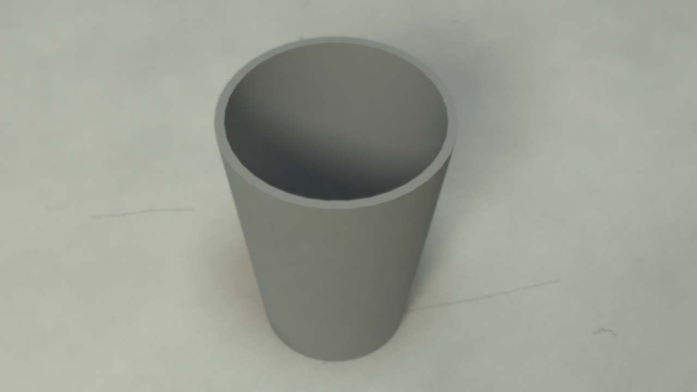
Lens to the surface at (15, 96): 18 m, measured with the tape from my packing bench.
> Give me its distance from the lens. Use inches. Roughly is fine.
18 m can't be right. It looks like about 18 inches.
